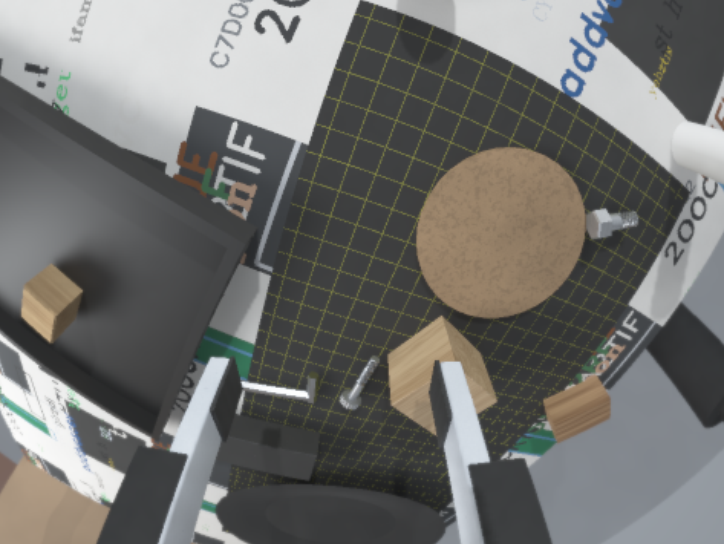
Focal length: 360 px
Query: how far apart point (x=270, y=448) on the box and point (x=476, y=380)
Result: 162 mm.
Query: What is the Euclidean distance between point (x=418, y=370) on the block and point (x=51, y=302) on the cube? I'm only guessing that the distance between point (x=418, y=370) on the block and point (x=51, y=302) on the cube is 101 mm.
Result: 243 mm.
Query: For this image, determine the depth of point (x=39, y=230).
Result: 186 mm.
